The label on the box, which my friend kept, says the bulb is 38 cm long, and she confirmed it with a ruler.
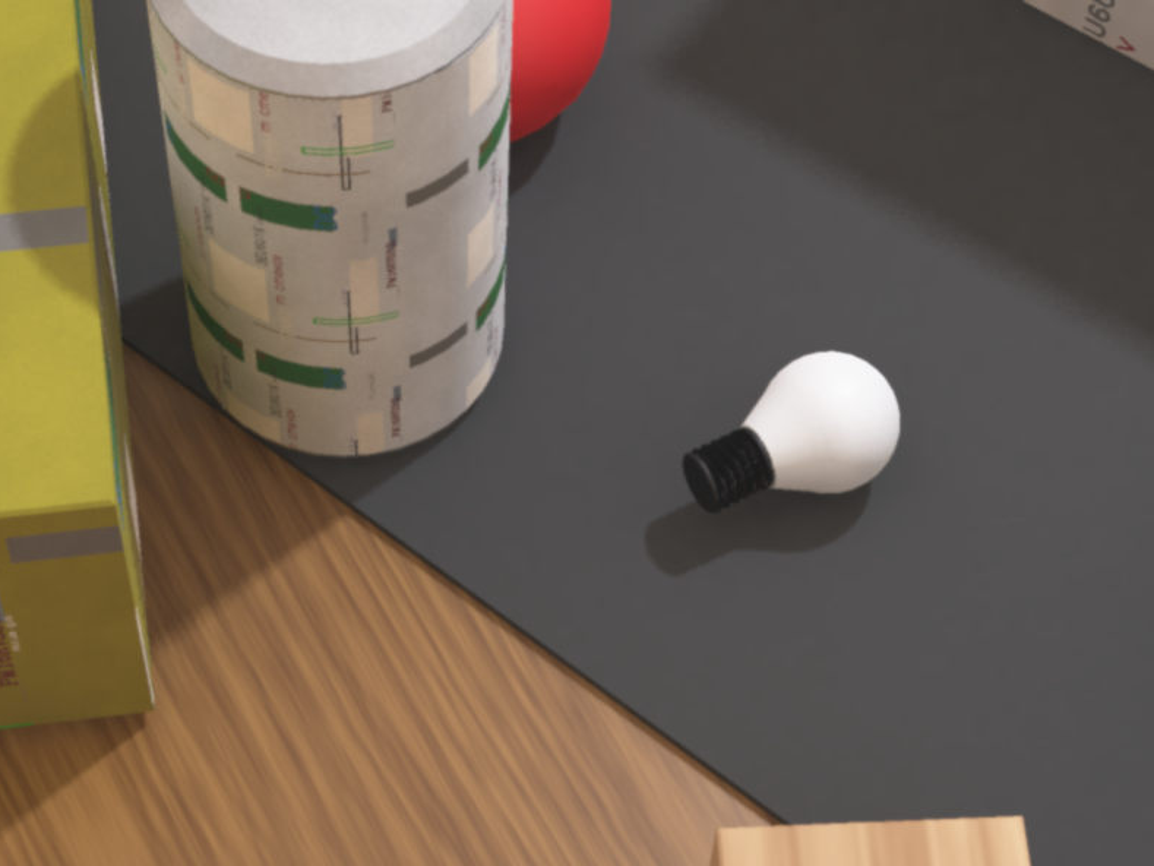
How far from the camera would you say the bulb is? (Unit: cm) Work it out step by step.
38 cm can't be right, so I'll go by the picture.
True size ≈ 3.8 cm
Edges: (711, 441), (899, 411)
Size in pixels = sqrt((899 - 711)^2 + (441 - 411)^2) = 190 px
Focal length ≈ 2840 px
Depth = focal length * true size / size in pixels = 2840 * 3.8 / 190 = 56.8 cm
